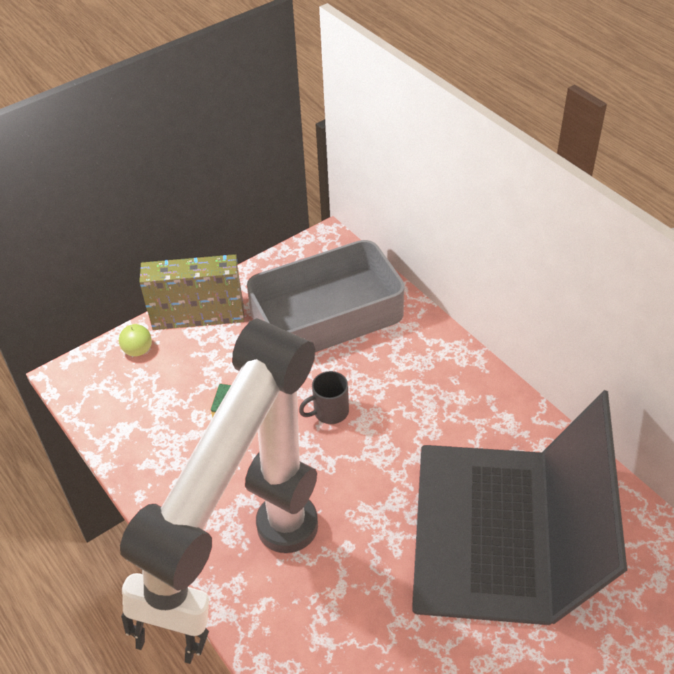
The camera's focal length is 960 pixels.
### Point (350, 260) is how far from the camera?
The z-distance from the camera to point (350, 260) is 2.19 metres.

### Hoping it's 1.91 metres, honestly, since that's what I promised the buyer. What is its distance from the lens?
The distance from the camera to point (350, 260) is 2.19 metres.

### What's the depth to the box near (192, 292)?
Measured from the camera, the box near (192, 292) is 2.05 metres away.

